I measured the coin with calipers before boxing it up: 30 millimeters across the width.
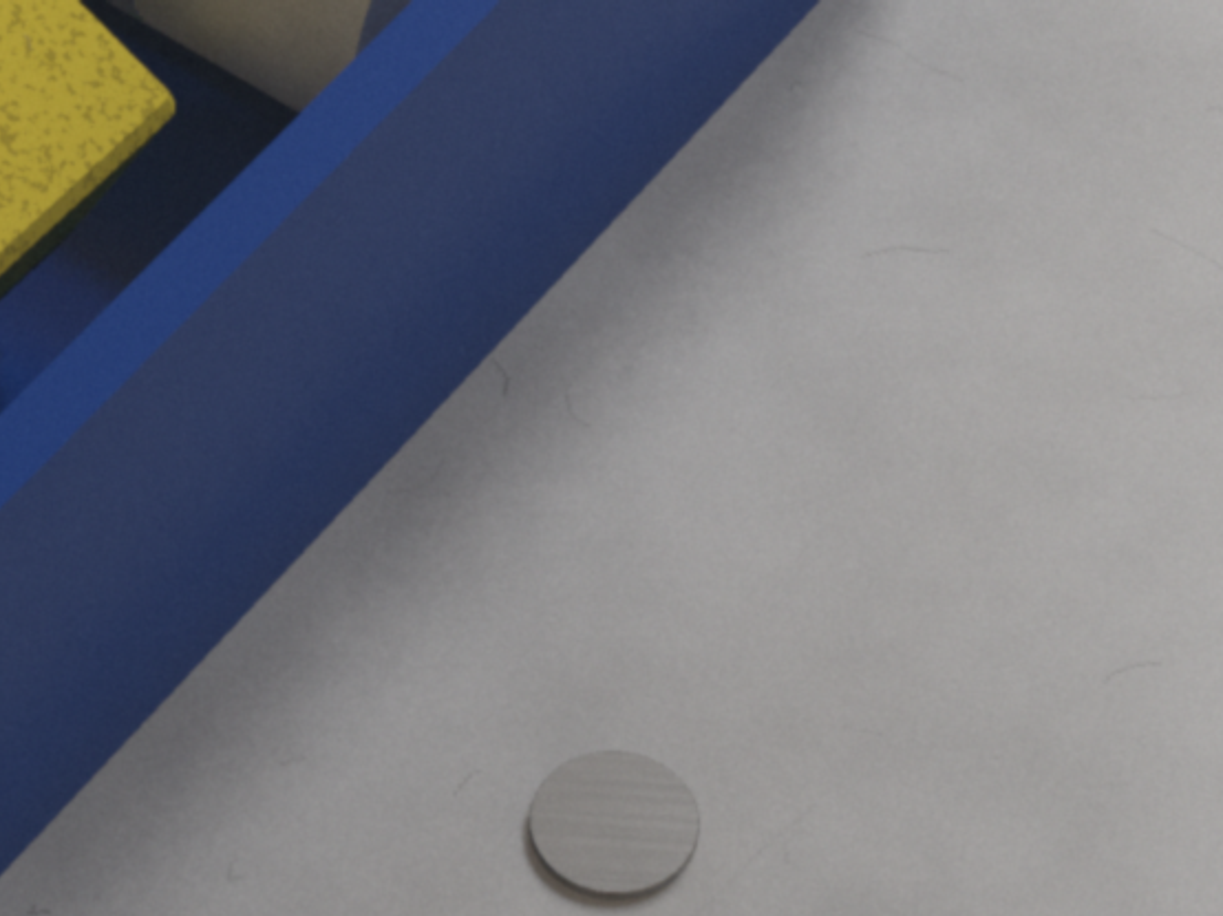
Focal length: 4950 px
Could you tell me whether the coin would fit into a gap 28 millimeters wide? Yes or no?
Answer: No
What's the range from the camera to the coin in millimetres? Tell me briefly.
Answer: The camera is 885 millimeters from the coin.
